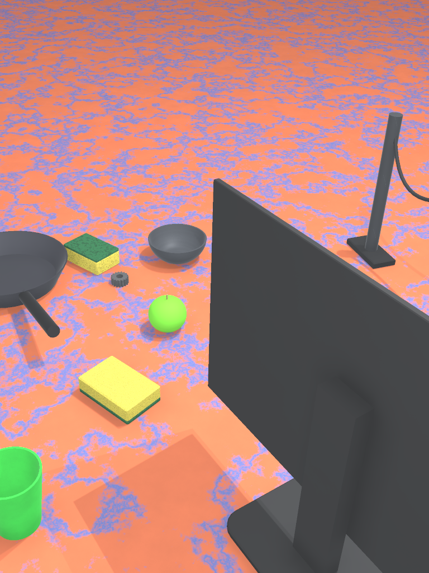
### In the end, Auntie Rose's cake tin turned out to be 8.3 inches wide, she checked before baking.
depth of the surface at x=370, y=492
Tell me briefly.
26.8 inches, roughly.

